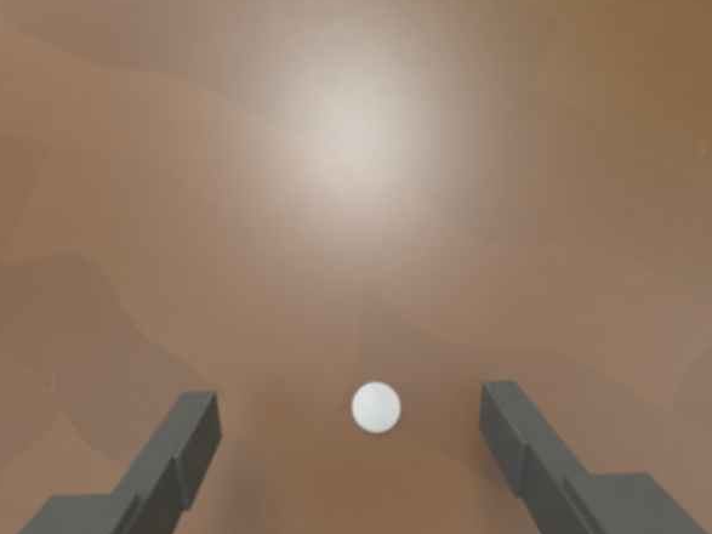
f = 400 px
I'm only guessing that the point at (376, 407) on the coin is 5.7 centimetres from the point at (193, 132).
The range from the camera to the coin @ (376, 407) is 16.3 centimetres.
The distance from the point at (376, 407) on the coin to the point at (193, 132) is 16.3 centimetres.
